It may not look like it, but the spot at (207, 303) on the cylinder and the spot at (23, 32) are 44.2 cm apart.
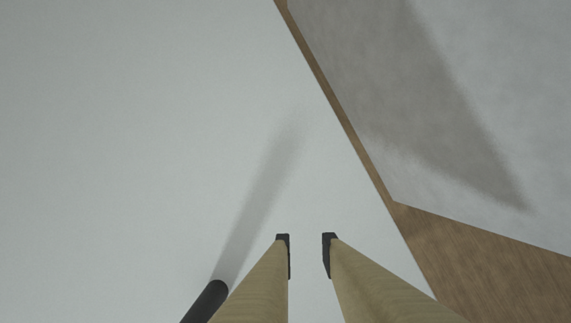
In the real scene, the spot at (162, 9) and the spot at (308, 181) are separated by 30.7 cm, point to point.
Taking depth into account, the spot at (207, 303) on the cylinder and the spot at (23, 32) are 44.2 cm apart.
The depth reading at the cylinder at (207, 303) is 22.5 cm.
